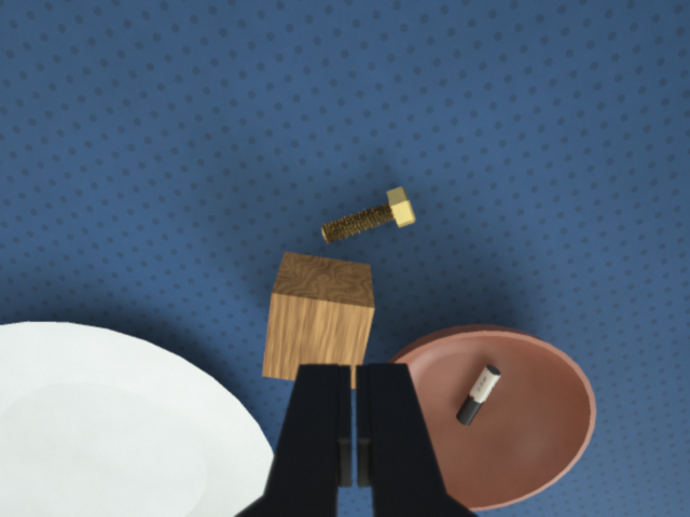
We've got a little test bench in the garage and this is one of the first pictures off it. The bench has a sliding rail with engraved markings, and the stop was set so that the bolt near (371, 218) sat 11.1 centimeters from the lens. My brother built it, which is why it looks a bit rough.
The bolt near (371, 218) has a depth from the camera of 11.1 centimeters.
